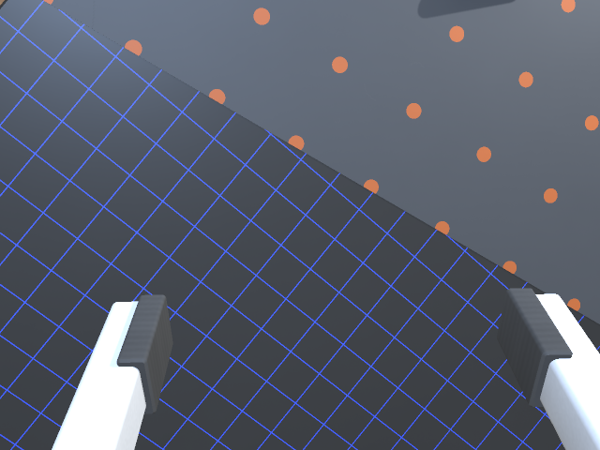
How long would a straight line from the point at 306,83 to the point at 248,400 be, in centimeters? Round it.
18 cm.

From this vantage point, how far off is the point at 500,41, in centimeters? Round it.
34 cm.

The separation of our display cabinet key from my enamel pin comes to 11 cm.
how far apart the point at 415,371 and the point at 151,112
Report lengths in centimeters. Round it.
22 cm.

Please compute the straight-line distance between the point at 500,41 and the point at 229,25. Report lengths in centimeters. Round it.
16 cm.

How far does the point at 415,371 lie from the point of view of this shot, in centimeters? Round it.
35 cm.

